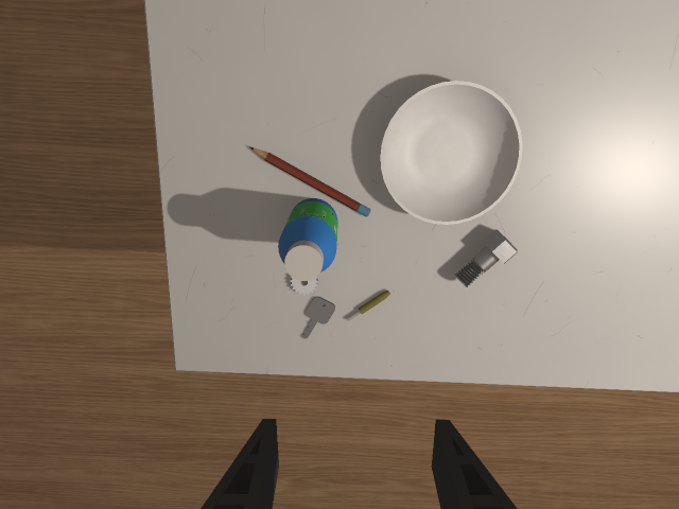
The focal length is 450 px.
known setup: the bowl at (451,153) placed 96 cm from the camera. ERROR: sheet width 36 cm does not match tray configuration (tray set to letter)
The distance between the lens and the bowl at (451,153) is 96 cm.
